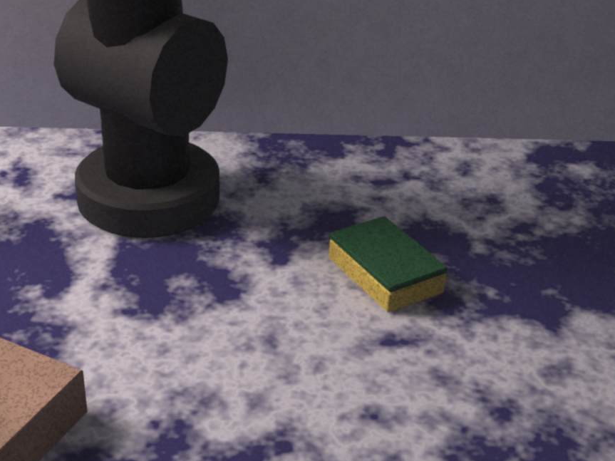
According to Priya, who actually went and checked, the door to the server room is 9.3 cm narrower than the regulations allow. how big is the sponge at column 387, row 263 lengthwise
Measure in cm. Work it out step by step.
Distance ≈ 79.6 cm
Edges: (349, 226), (426, 298)
Apparent span = √((426 − 349)² + (298 − 226)²) = 105 px
Focal length ≈ 980 px
Physical span = distance × apparent span / focal length = 79.6 × 105 / 980 = 8.5 cm
